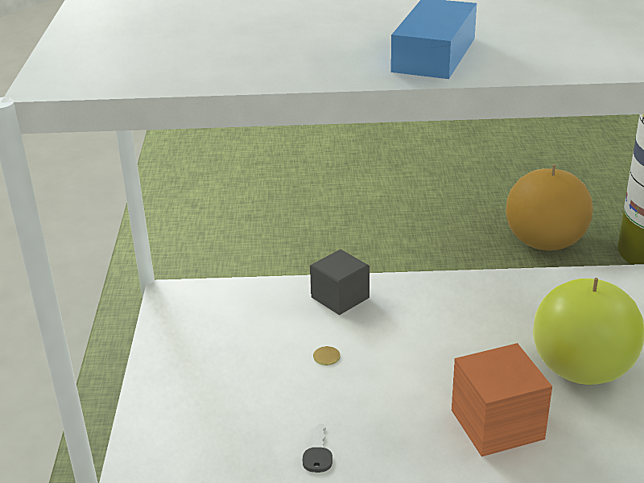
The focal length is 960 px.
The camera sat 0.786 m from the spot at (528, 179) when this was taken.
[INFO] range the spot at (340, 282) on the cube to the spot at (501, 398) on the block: 0.171 m
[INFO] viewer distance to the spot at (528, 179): 0.786 m
